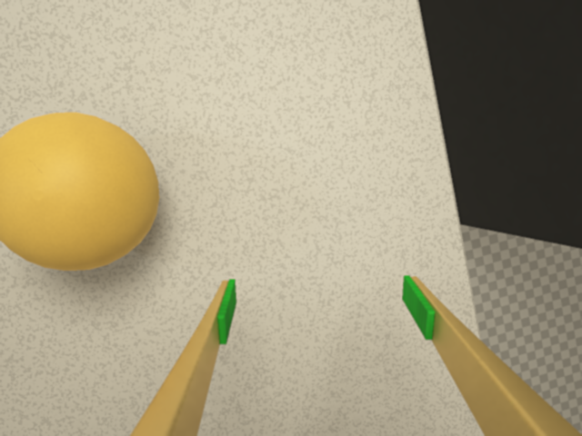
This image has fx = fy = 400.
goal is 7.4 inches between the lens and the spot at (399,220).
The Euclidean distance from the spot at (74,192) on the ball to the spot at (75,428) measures 4.9 inches.
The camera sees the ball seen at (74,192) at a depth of 4.7 inches.
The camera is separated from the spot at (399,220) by 7.5 inches.
